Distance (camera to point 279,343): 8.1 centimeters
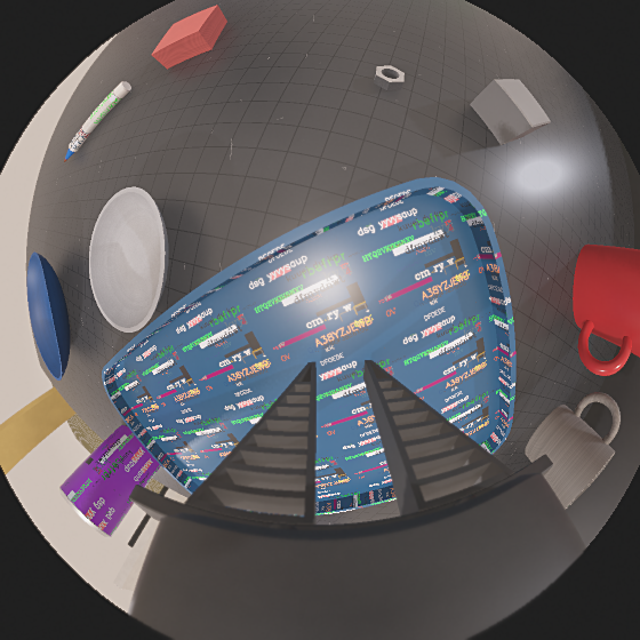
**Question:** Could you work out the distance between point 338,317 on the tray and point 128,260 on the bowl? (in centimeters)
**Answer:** 10.4

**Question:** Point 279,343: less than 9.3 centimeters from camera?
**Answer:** Yes.

